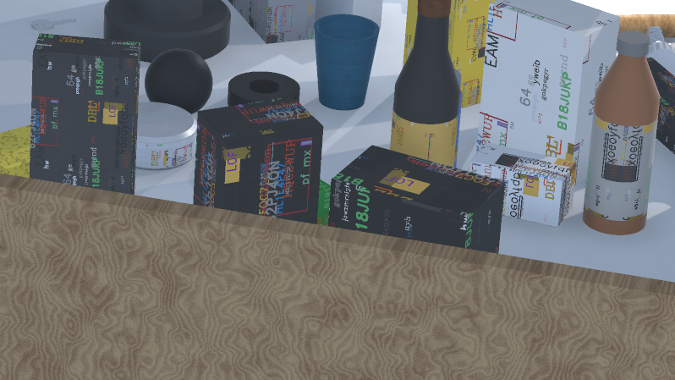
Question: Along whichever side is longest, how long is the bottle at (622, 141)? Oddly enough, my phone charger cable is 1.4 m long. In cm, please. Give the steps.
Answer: Distance from the camera ≈ 312.7 cm
Endpoints: (613, 233), (634, 31)
Apparent size = √((634 - 613)² + (233 - 31)²) = 203 px
Focal length ≈ 3390 px
True size = distance from the camera × apparent size / focal length = 312.7 × 203 / 3390 = 18.7 cm
